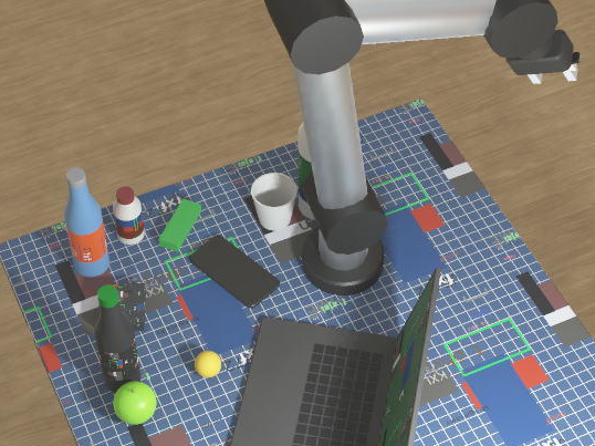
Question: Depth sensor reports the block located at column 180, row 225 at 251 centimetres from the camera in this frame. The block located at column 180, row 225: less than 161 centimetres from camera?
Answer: no

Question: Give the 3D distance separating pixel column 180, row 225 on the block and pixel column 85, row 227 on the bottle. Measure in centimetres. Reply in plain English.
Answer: Straight line: 21 centimetres.

